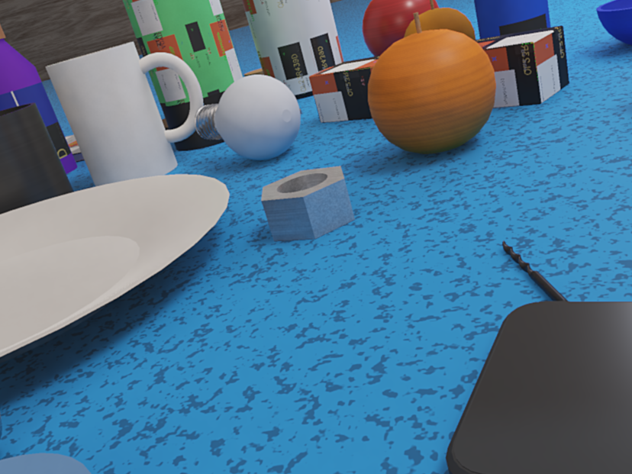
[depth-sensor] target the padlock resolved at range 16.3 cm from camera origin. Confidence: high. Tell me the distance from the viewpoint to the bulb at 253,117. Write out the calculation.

Actual size ≈ 5.5 cm
Endpoints: (220, 99), (296, 135)
Apparent size = sqrt((296 - 220)^2 + (135 - 99)^2) = 84 px
Focal length ≈ 650 px
Distance from the camera = focal length * actual size / apparent size = 650 * 5.5 / 84 = 42.6 cm
